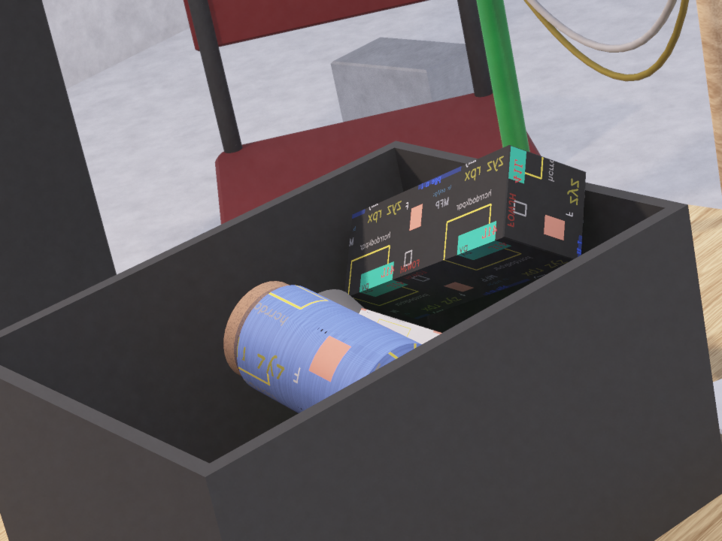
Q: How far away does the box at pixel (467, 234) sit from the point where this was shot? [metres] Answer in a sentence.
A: The box at pixel (467, 234) is at a depth of 1.303 m.
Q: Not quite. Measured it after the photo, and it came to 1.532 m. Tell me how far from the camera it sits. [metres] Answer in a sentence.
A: The range from the camera to the box at pixel (467, 234) is 1.532 m.
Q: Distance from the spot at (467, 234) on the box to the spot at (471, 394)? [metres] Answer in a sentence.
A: The vector from the spot at (467, 234) on the box to the spot at (471, 394) has a length of 0.198 m.
